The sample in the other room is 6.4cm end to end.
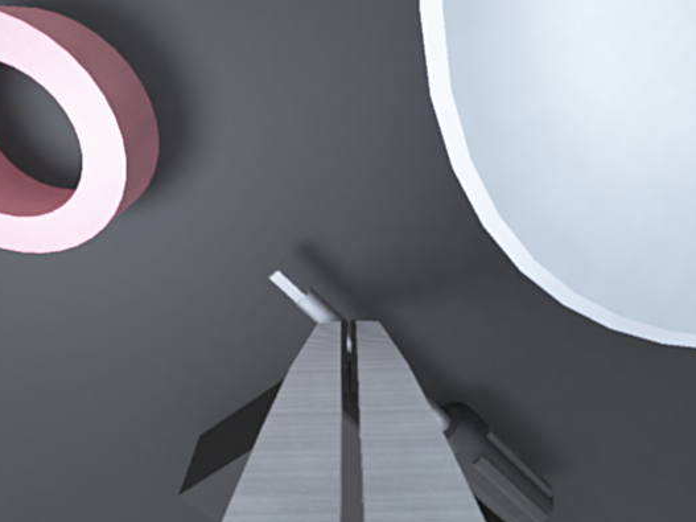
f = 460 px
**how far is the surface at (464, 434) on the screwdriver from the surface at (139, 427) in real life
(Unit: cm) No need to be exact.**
approximately 11cm

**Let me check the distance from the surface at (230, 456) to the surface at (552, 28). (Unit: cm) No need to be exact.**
approximately 13cm

